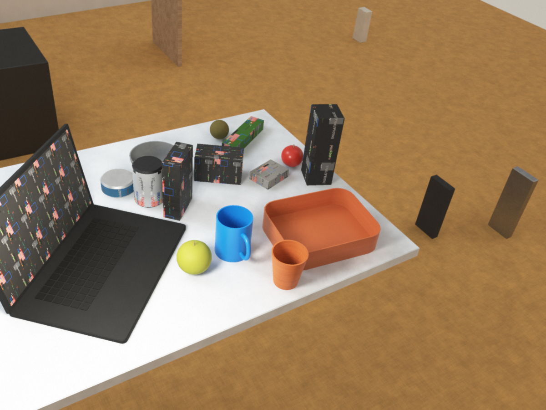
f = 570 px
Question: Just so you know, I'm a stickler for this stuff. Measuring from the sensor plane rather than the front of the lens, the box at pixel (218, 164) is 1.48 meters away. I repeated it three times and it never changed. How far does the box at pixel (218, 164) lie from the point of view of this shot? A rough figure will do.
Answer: 1.48 meters

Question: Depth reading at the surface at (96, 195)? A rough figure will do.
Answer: Around 1.43 meters

